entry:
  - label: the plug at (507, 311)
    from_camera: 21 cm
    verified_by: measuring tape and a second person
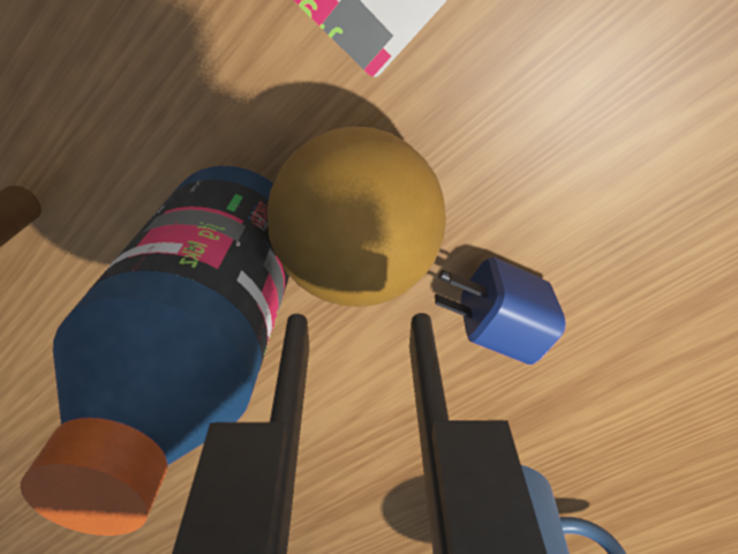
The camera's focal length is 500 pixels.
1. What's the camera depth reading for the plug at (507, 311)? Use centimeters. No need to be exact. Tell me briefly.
Using the given value, 21 cm.
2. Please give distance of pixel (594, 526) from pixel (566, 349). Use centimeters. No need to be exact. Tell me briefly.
14 cm
